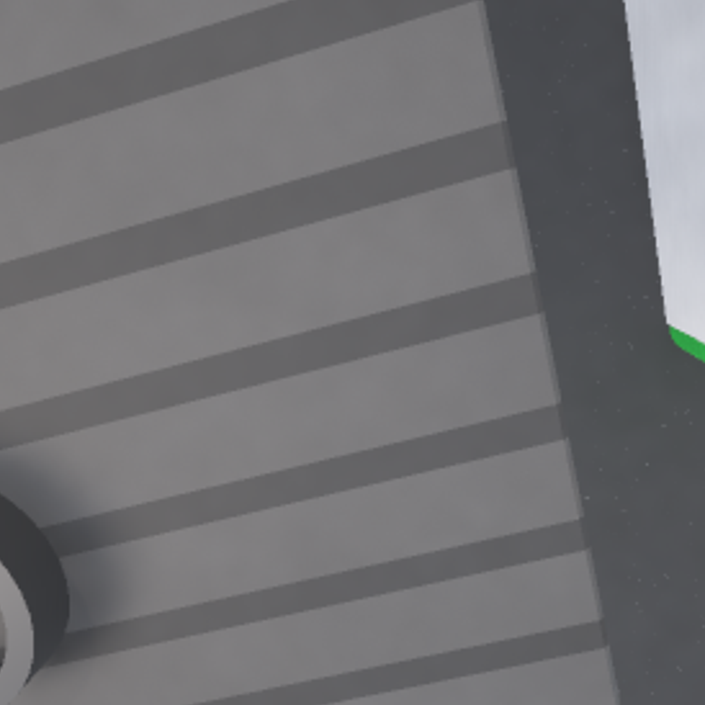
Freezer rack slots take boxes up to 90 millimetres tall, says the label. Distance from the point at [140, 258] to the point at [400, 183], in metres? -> 0.083 meters
